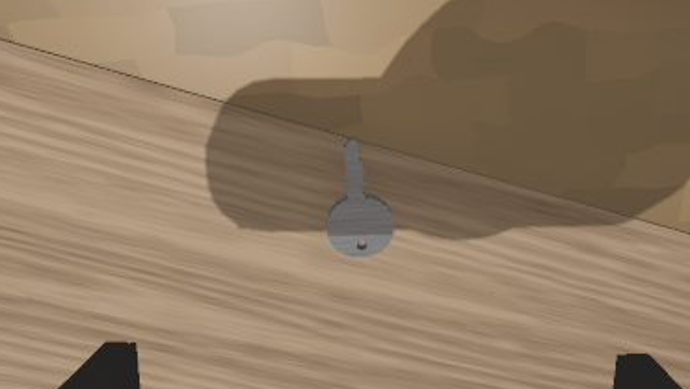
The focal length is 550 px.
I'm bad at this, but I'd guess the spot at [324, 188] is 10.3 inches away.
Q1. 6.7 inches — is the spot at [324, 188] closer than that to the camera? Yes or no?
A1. No.

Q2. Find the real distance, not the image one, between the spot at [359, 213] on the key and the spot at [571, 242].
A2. 3.4 inches.

